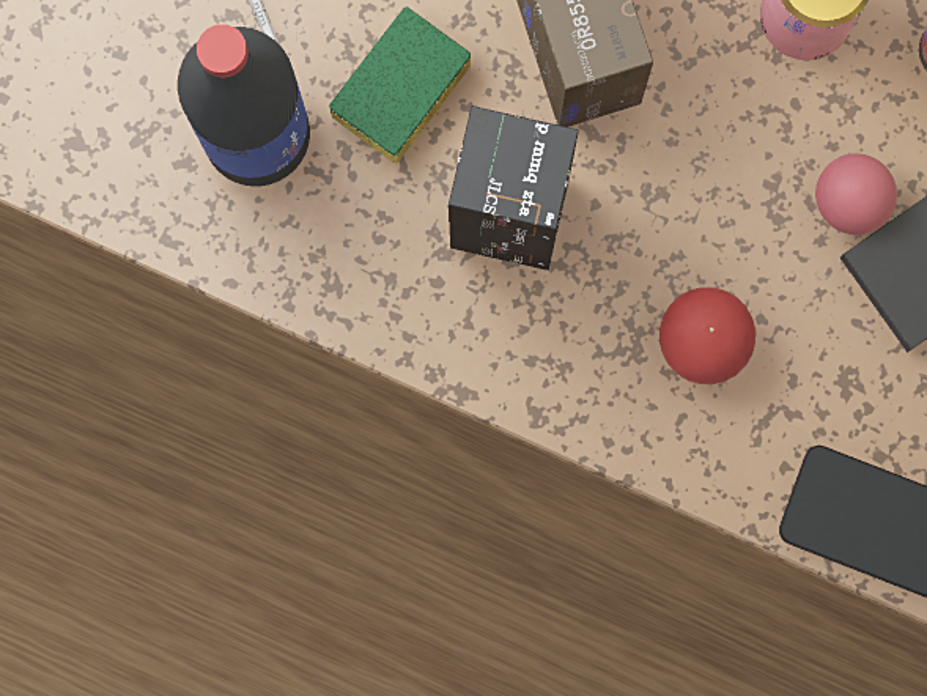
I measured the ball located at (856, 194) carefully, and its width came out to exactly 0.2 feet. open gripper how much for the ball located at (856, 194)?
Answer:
The stated value is 0.2 feet.
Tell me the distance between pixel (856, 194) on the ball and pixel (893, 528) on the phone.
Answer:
Straight line: 0.8 feet.
